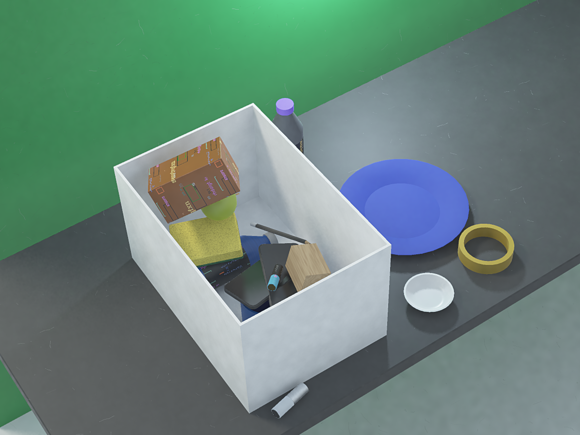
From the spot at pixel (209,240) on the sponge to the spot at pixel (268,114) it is 0.56 meters.
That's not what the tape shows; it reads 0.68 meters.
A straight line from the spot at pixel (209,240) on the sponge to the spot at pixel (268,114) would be 0.68 meters long.
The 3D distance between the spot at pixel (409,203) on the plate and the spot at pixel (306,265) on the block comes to 0.41 meters.
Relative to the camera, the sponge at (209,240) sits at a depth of 2.2 meters.
